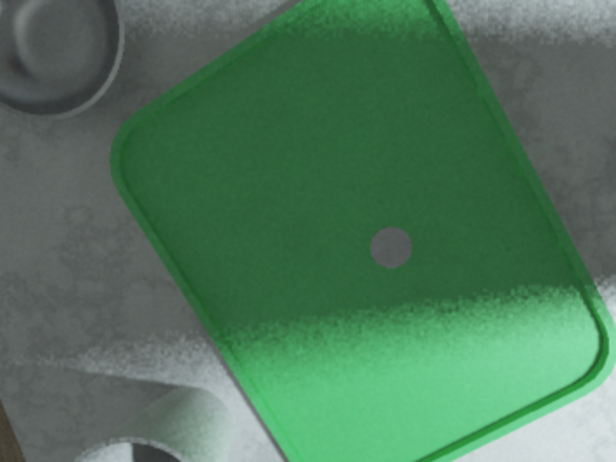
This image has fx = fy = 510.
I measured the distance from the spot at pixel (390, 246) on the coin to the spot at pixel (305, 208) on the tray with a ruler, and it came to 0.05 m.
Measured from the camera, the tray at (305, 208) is 0.274 m away.
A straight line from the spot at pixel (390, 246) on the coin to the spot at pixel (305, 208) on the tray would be 0.05 m long.
